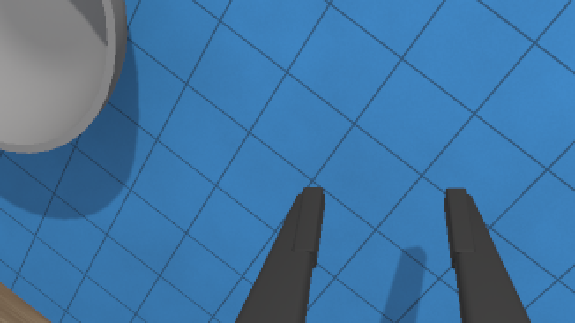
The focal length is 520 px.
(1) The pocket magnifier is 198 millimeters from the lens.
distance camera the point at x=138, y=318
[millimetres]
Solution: 258 millimeters.
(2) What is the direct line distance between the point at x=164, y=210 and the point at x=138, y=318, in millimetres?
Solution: 62 millimeters.
